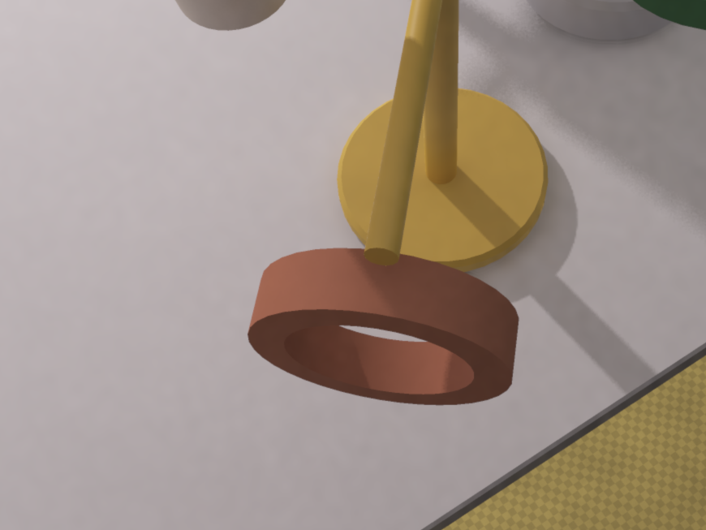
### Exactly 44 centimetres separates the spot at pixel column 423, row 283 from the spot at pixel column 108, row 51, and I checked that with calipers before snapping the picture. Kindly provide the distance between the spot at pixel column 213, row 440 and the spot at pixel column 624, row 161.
32.7 centimetres

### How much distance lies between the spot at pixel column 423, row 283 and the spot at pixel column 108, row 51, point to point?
44 centimetres

